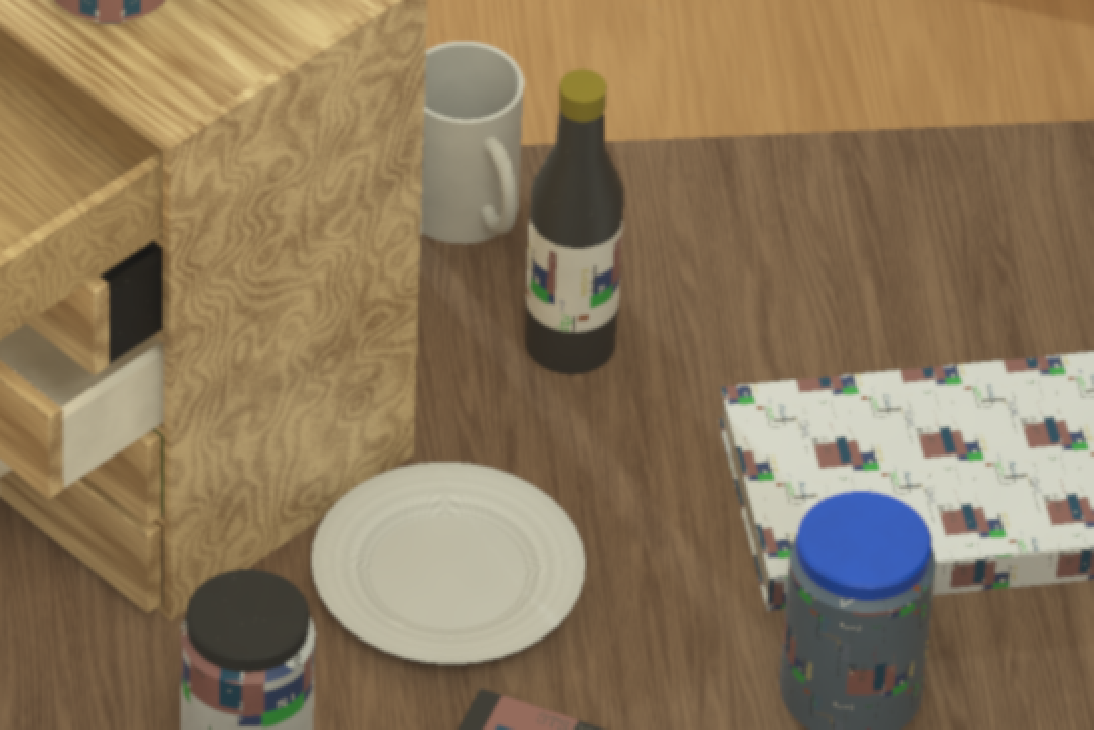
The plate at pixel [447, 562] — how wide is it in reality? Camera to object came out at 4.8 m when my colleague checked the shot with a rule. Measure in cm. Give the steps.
Distance ≈ 480.0 cm (as stated)
Edge pixels: (312, 563), (584, 563)
Apparent size = 584 - 312 = 272 px
Focal length ≈ 7650 px
True size = distance · apparent size / focal length = 480.0 · 272 / 7650 = 17.1 cm
